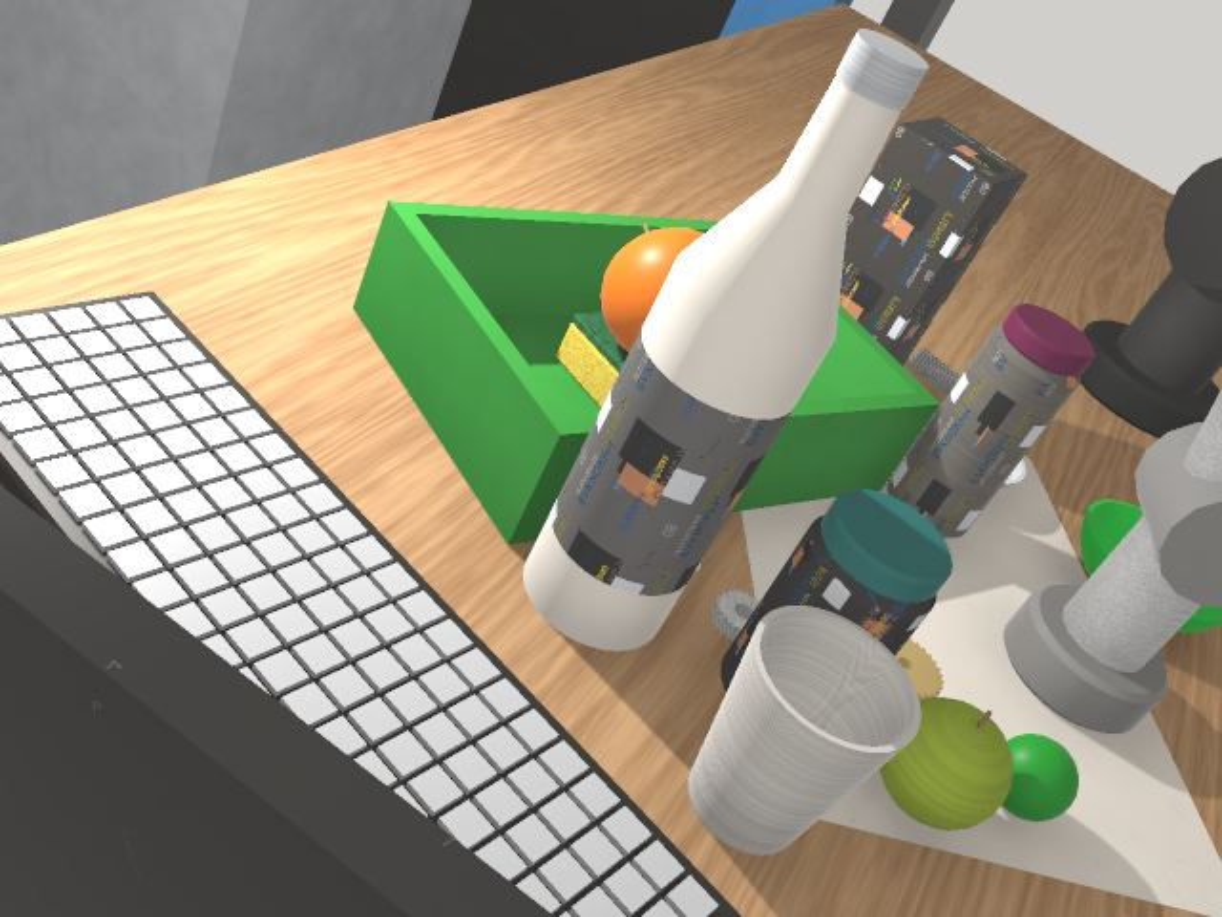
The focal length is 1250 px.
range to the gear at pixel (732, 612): 0.652 m
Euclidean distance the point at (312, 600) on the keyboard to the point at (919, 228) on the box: 0.48 m
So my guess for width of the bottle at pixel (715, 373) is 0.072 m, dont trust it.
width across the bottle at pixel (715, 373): 0.073 m
